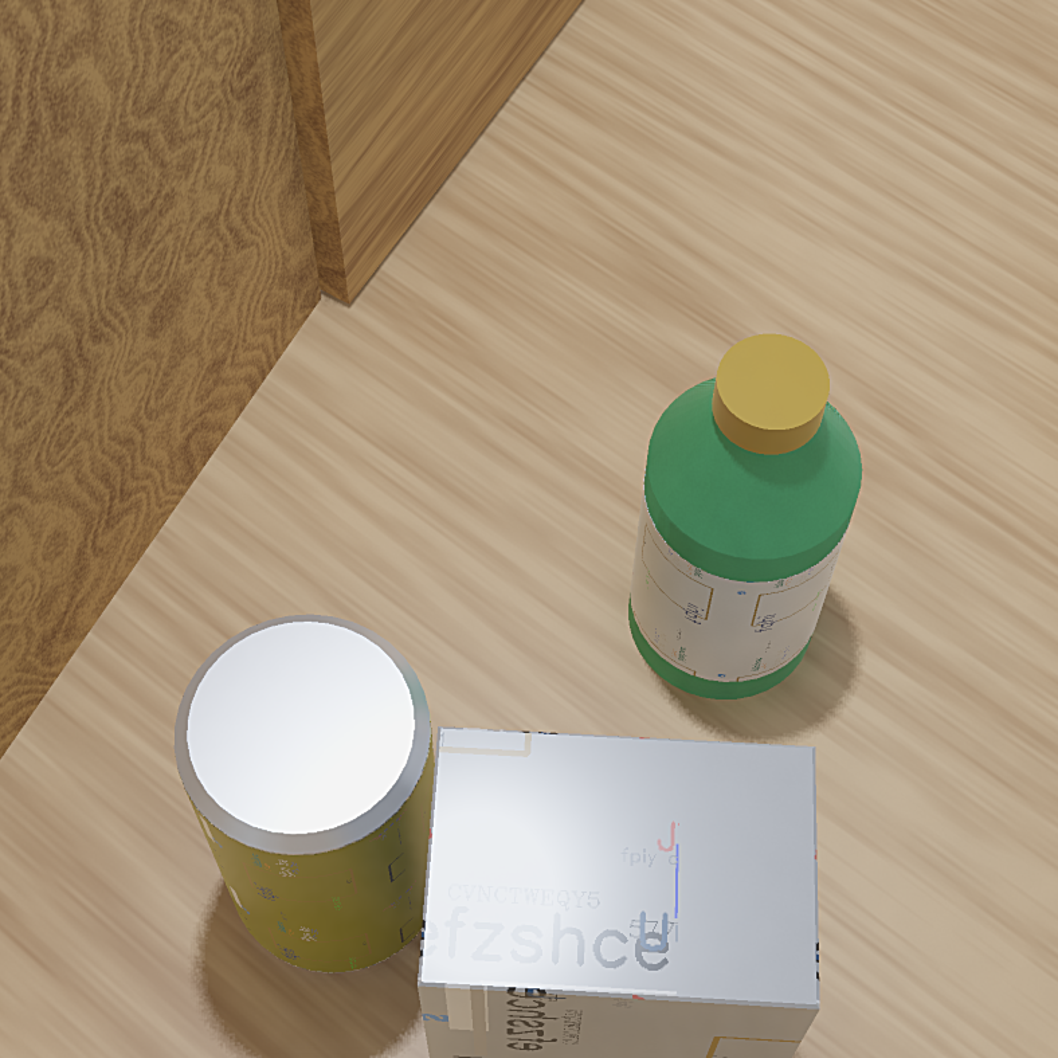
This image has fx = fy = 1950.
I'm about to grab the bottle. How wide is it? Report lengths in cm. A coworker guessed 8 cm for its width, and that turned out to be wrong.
about 5.9 cm
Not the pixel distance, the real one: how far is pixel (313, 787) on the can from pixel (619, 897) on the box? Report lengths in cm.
about 9.5 cm
